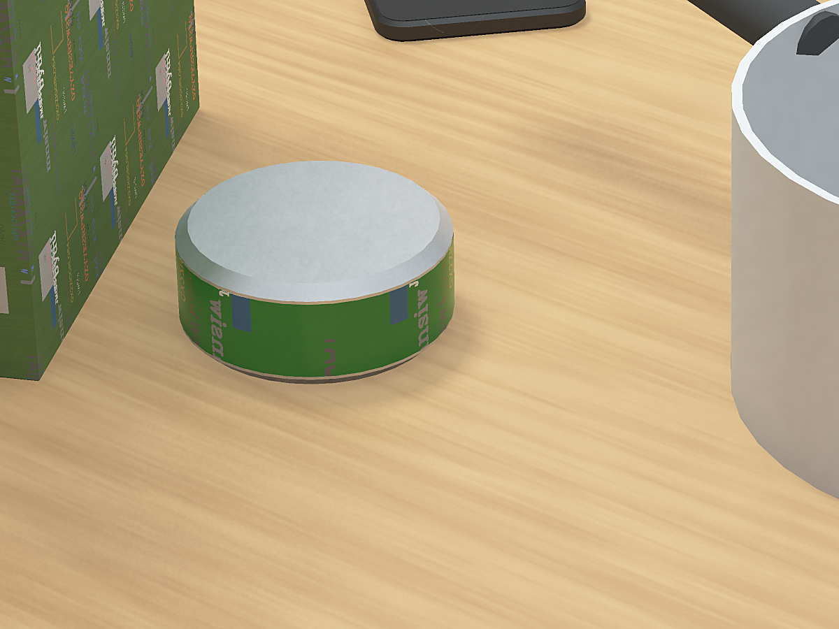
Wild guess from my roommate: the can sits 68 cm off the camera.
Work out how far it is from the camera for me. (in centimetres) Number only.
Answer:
102.2
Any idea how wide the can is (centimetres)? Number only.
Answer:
8.4
